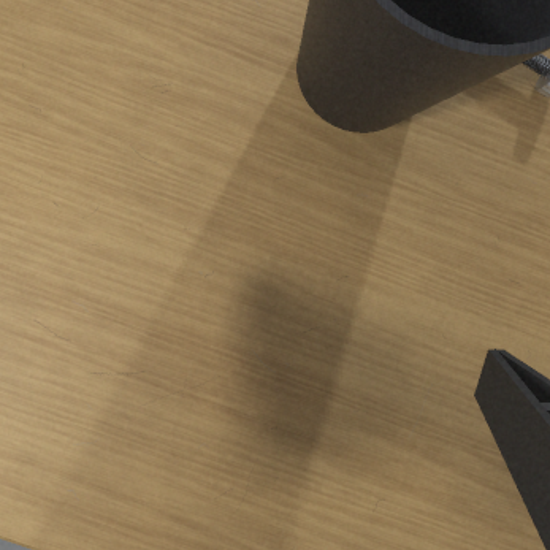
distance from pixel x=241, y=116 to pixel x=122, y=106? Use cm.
roughly 5.2 centimetres
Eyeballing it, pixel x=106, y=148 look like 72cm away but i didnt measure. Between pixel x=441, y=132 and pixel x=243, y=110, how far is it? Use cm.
roughly 9 centimetres
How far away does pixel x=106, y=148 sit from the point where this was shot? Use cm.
roughly 22.1 centimetres
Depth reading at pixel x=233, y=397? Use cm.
roughly 22.6 centimetres
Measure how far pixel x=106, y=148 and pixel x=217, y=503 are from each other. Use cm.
roughly 15.2 centimetres
